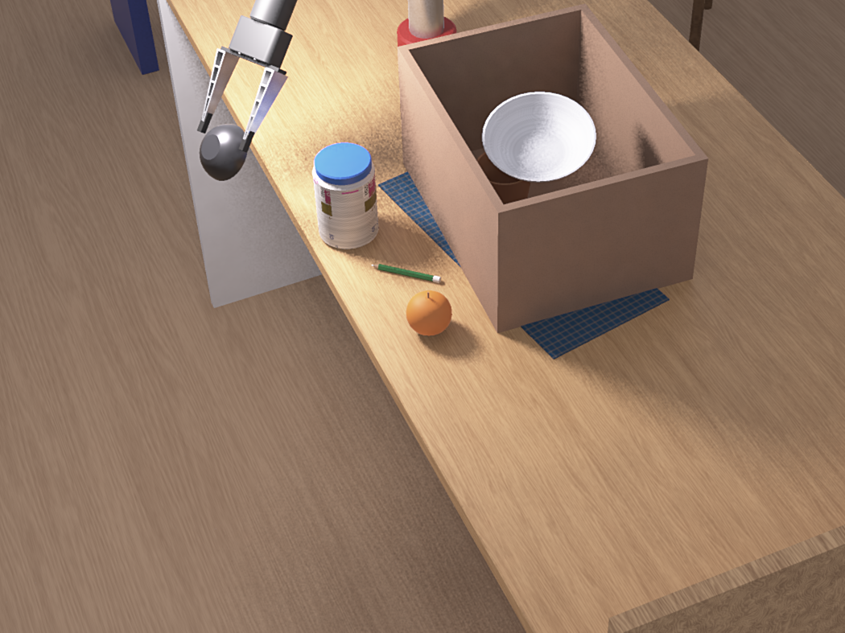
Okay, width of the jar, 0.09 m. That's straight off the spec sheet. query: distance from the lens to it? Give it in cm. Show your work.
Actual size = 9.0 cm, as given
Edges: (315, 198), (376, 193)
Apparent size = √((376 − 315)² + (198 − 193)²) = 61 px
Focal length ≈ 1510 px
Depth = focal length × actual size ÷ apparent size = 1510 × 9.0 ÷ 61 = 222.8 cm
